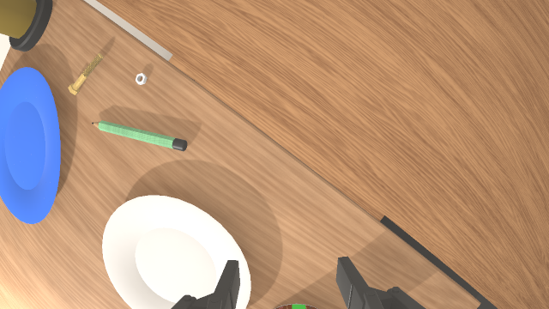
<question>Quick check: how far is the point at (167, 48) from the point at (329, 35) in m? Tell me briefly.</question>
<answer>Close to 0.618 metres.</answer>
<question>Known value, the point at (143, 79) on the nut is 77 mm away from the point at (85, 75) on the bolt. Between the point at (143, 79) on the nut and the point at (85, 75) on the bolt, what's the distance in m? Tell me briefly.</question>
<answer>It's 0.077 metres.</answer>
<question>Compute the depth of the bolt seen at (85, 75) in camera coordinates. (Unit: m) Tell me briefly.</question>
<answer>0.207 metres from the camera.</answer>
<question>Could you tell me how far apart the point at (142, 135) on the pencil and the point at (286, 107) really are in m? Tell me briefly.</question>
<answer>0.704 metres</answer>
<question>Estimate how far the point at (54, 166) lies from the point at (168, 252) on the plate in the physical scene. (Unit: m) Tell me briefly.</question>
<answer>It comes to 0.164 metres.</answer>
